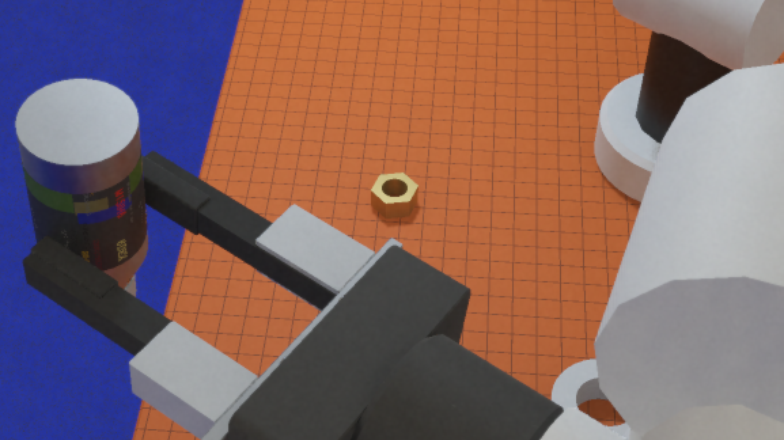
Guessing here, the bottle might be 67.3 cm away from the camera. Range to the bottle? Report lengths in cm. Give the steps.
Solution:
True size ≈ 6.8 cm
Edge pixels: (73, 79), (89, 261)
Size in pixels = √((89 − 73)² + (261 − 79)²) = 183 px
Focal length ≈ 1310 px
Depth = focal length × true size / size in pixels = 1310 × 6.8 / 183 = 48.7 cm
